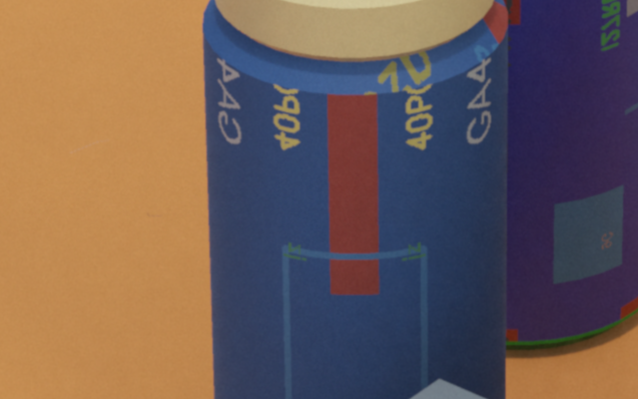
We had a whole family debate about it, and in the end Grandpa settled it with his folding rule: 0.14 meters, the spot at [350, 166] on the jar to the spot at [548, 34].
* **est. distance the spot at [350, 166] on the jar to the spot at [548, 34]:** 0.14 meters
